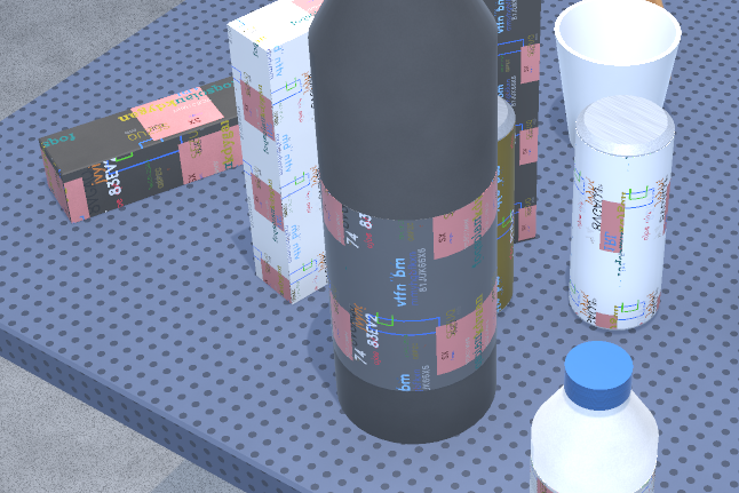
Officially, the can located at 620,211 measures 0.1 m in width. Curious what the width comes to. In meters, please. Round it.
0.1
